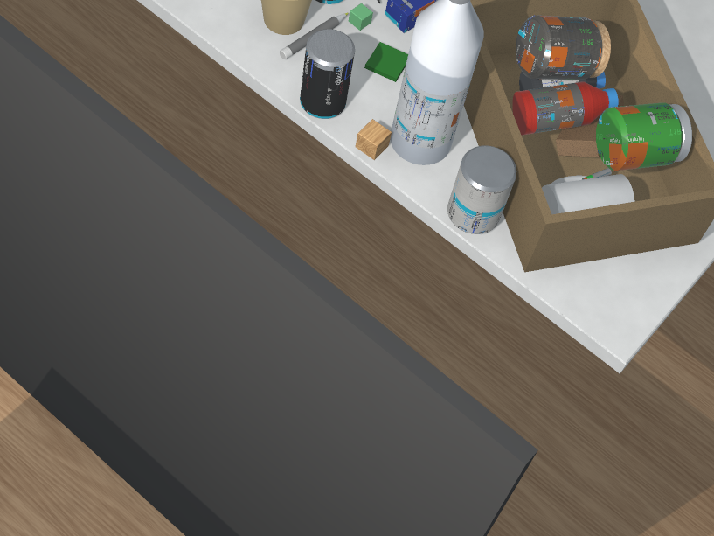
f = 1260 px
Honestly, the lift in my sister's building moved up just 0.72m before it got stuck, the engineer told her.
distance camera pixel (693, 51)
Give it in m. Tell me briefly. The camera is 1.93m from pixel (693, 51).
